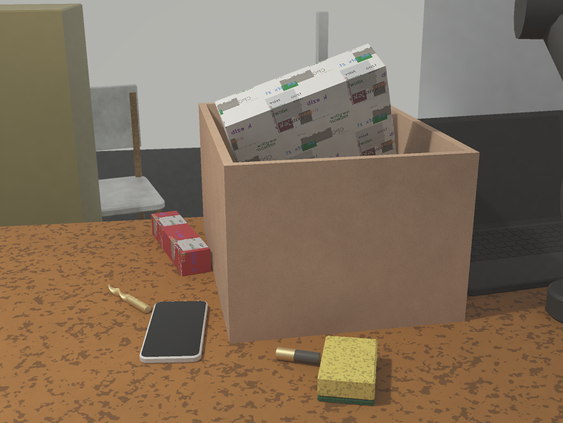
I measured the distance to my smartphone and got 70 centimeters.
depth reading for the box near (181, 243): 104.9 centimeters
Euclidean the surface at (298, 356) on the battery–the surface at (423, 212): 22.4 centimeters
